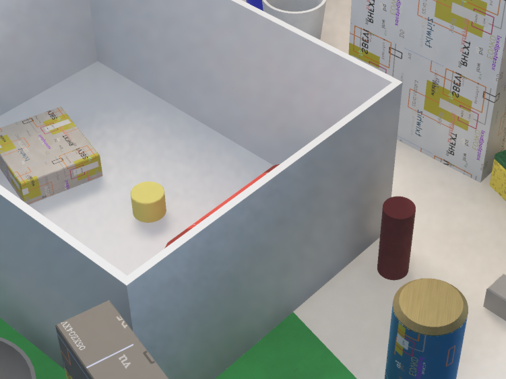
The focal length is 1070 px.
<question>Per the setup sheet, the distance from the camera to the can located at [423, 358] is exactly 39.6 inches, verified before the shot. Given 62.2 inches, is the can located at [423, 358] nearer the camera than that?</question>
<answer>yes</answer>
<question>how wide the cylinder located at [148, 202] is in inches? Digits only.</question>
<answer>1.6</answer>
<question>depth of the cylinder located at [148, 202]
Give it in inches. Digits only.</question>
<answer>51.1</answer>
